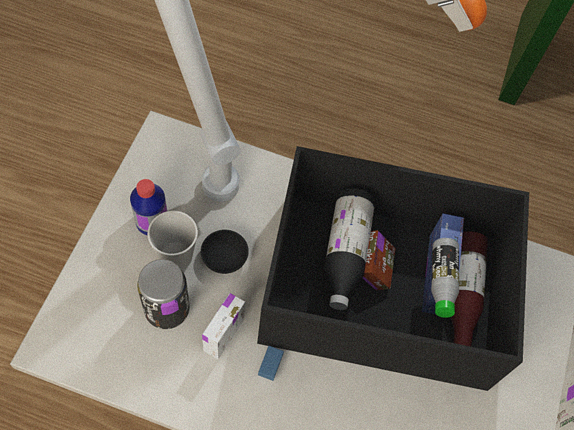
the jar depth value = 116 cm
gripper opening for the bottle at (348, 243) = 7 cm
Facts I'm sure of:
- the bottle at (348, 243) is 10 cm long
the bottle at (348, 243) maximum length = 10 cm
